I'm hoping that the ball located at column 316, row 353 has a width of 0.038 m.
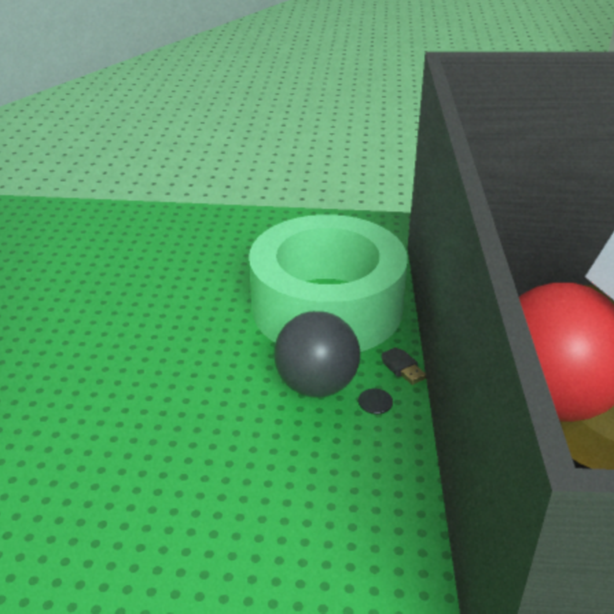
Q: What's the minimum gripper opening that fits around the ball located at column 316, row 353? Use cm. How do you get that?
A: Depth ≈ 48.7 cm
Opposite edges: (274, 354), (359, 354)
Span in the image = 359 − 274 = 85 px
Focal length ≈ 770 px
Physical span = depth × span in the image ÷ focal length = 48.7 × 85 ÷ 770 = 5.4 cm
